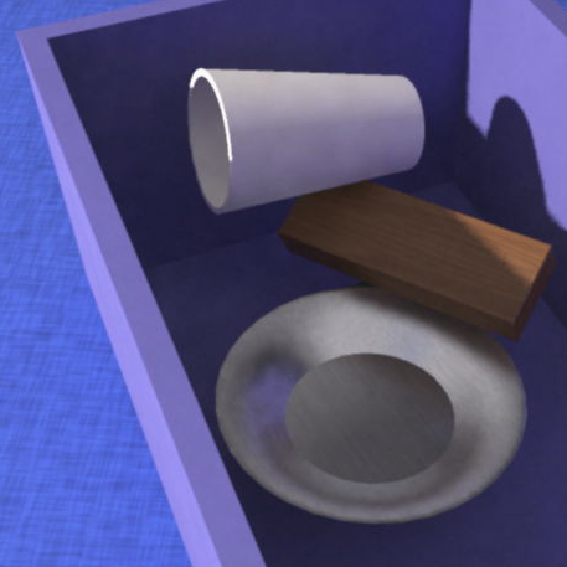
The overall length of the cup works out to 12.3 centimetres.
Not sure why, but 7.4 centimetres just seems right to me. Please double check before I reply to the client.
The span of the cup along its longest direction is 12.3 centimetres.
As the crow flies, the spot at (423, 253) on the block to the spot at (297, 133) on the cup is 8.9 centimetres.
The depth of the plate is 51.4 centimetres.
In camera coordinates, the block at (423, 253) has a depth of 52.6 centimetres.
